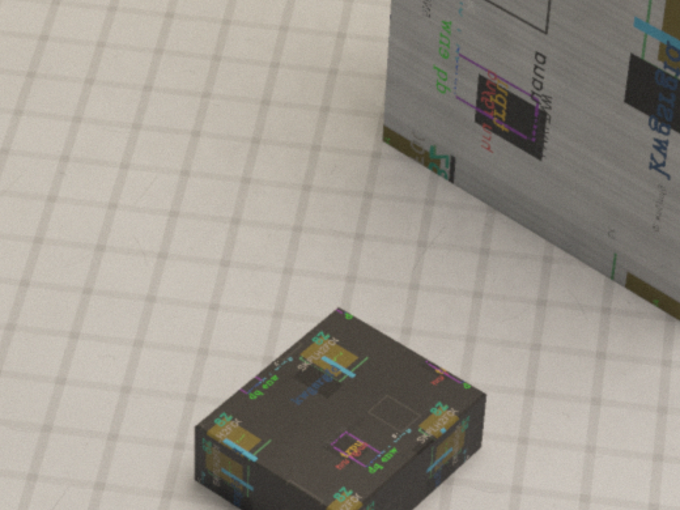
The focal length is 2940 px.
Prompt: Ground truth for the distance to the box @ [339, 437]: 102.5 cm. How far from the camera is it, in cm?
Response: 102.5

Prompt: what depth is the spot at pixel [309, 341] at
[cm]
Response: 105.9

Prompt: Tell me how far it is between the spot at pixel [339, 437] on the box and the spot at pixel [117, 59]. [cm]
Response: 25.8

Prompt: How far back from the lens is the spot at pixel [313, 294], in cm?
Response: 111.9

